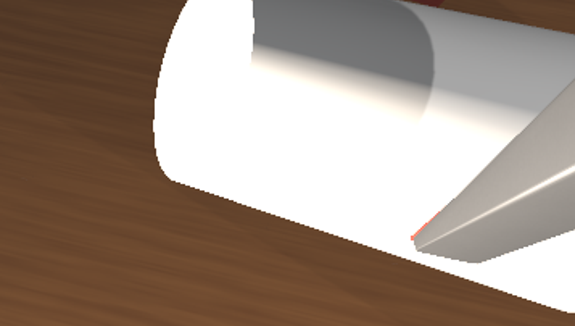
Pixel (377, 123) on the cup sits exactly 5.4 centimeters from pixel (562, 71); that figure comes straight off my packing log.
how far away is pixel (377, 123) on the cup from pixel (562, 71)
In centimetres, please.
5.4 centimeters
